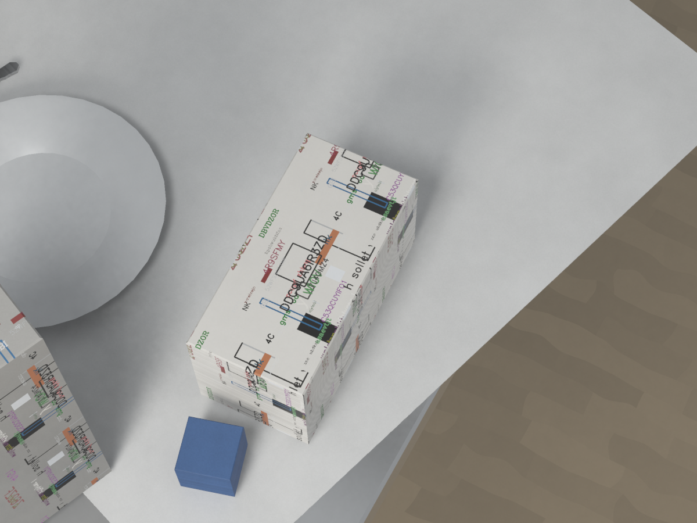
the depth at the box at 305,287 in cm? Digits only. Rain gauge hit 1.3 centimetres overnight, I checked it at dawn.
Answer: 71.5
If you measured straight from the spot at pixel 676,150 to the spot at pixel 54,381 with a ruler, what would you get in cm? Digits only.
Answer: 38.9
